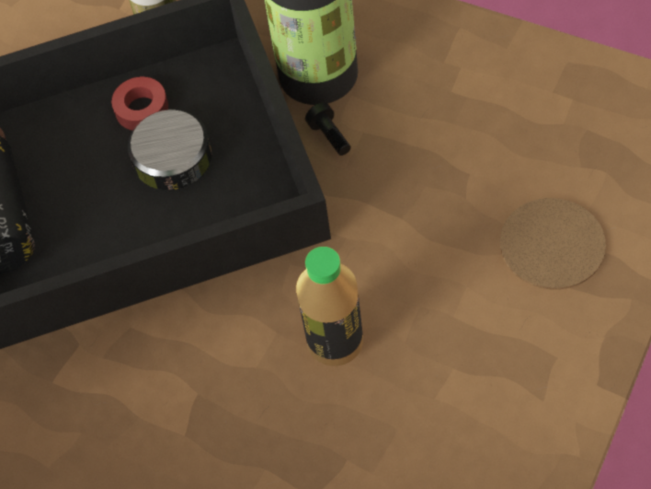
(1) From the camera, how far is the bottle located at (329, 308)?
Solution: About 1134 millimetres
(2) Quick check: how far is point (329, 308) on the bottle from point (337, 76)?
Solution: About 323 millimetres
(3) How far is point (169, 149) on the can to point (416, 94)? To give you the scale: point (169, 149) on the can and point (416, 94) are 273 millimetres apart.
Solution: 273 millimetres
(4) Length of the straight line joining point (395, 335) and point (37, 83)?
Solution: About 489 millimetres
